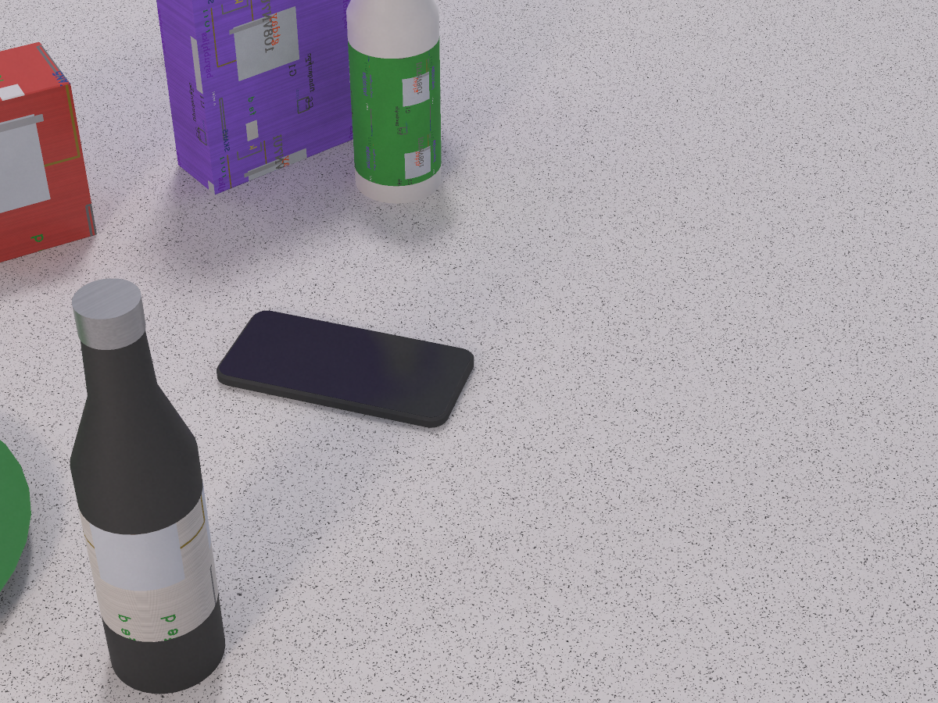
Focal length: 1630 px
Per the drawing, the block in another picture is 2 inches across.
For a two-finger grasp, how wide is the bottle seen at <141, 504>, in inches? approx. 2.3 inches
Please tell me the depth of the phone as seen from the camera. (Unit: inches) approx. 40.5 inches
